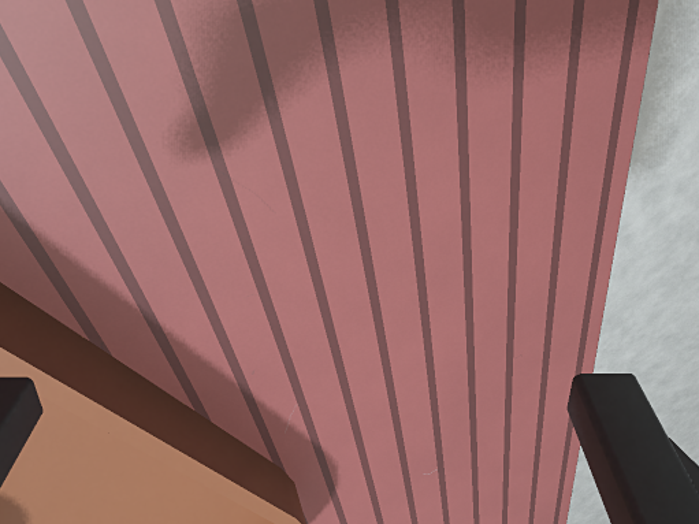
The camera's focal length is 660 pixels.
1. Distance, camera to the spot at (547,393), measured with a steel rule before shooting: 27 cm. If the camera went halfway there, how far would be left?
13.5 cm
